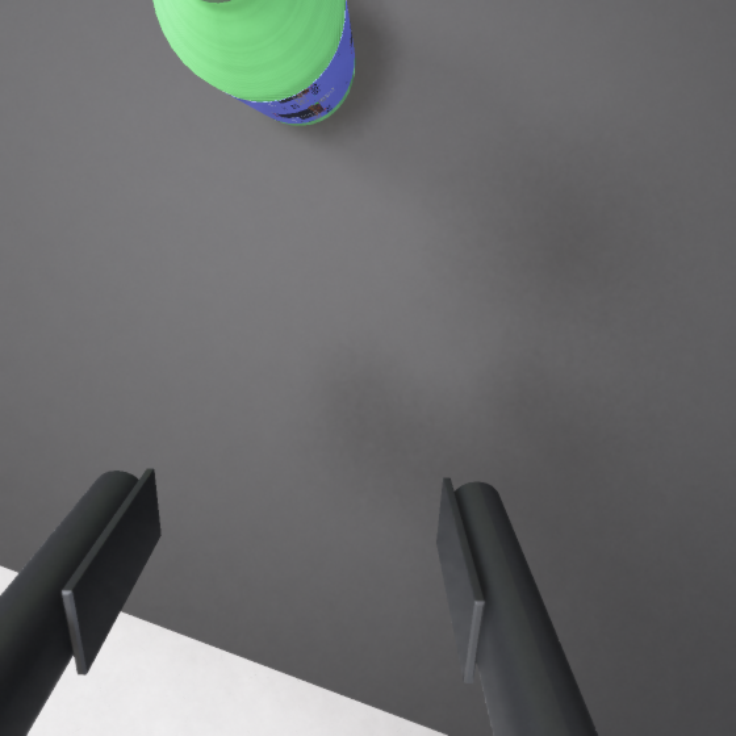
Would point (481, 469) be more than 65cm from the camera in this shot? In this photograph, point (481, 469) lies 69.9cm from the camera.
yep
